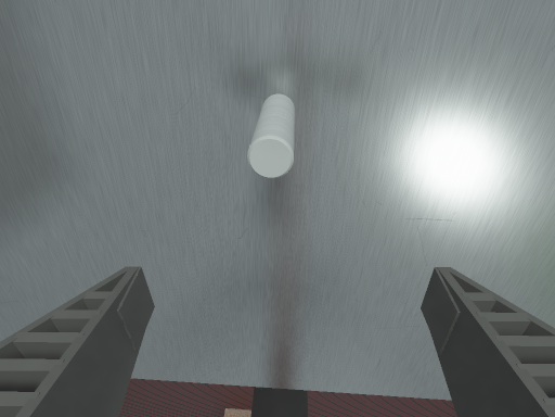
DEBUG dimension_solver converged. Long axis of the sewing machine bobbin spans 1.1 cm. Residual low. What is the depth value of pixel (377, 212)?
About 24.3 cm.

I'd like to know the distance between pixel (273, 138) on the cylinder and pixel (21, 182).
About 21.7 cm.

